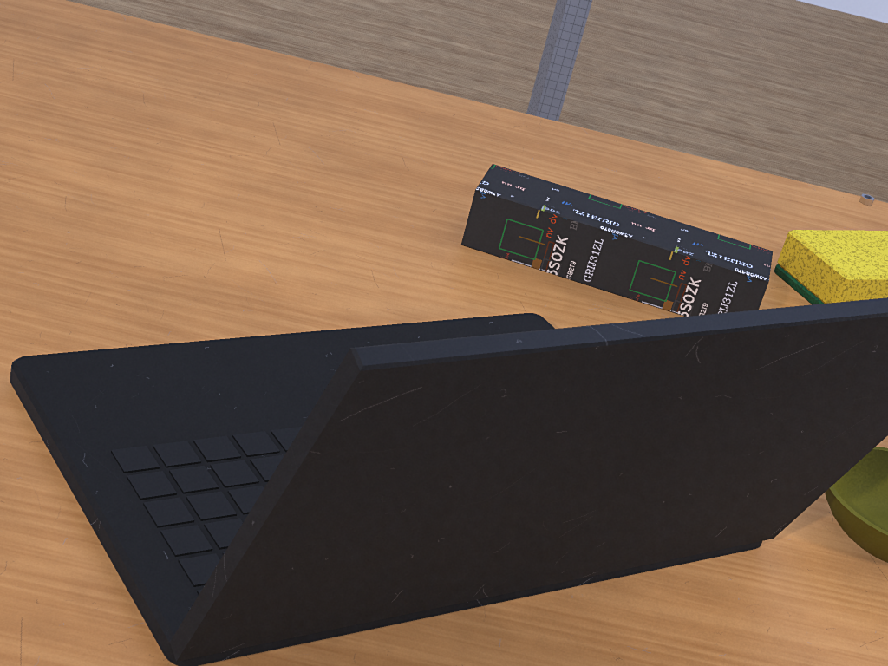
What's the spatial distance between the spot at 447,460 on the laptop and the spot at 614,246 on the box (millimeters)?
440 mm.
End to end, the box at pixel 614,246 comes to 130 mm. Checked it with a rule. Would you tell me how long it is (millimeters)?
130 mm.
